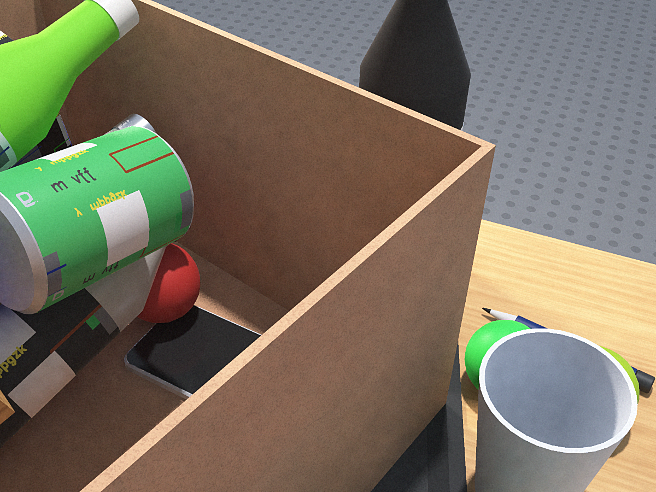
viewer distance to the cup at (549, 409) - 49.6 centimeters
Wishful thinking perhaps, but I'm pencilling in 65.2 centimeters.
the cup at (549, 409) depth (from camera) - 49.6 centimeters
